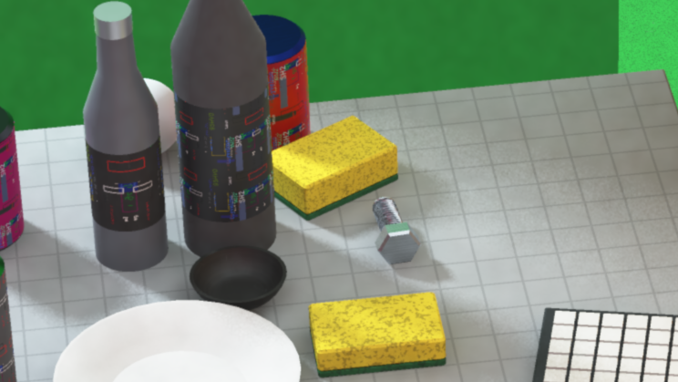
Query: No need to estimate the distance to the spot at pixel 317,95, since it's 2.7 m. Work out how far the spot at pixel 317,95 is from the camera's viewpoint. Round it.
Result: 2.7 m.
